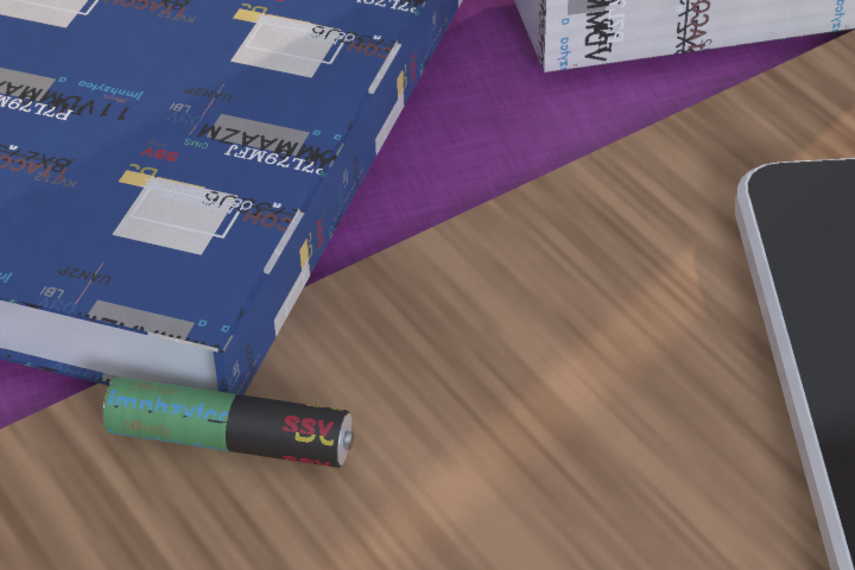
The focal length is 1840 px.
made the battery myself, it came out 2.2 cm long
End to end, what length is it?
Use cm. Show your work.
Actual span ≈ 2.2 cm (from the question)
There's nothing to calculate: the length is 2.2 cm.
